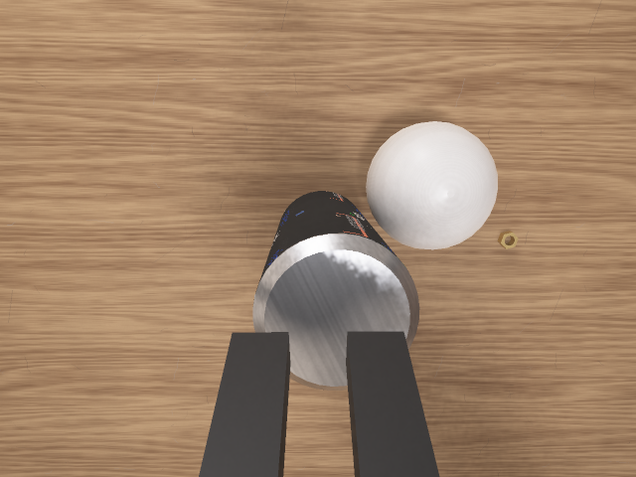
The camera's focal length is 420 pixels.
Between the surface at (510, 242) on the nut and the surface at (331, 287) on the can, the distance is 180 millimeters.
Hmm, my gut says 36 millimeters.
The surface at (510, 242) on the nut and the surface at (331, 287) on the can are 180 millimeters apart.
